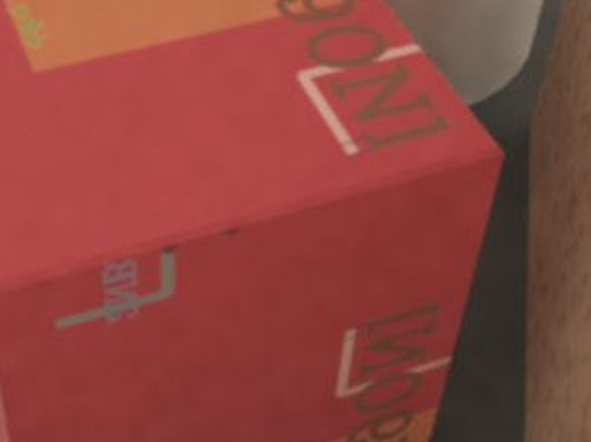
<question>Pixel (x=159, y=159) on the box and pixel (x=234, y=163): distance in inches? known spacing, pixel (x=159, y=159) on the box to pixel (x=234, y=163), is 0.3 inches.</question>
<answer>0.3 inches</answer>
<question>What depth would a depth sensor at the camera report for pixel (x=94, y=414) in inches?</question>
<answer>roughly 5.1 inches</answer>
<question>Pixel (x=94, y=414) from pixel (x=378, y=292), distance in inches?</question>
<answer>roughly 1.3 inches</answer>
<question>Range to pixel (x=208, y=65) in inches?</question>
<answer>roughly 5.1 inches</answer>
